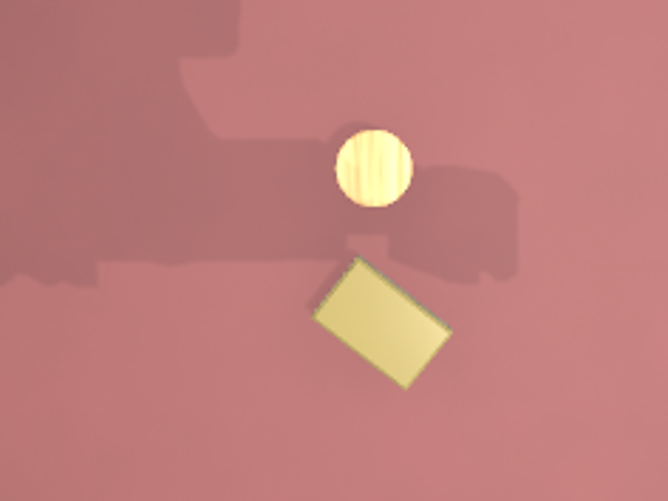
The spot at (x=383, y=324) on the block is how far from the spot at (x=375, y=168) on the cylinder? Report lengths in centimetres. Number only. 5.1
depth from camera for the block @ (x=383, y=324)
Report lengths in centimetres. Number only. 29.7
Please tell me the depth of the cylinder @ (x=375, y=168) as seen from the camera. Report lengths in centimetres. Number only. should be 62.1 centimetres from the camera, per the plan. 28.3
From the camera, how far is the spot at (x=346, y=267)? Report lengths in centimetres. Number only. 31.1
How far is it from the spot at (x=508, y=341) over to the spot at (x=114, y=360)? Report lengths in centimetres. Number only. 13.7
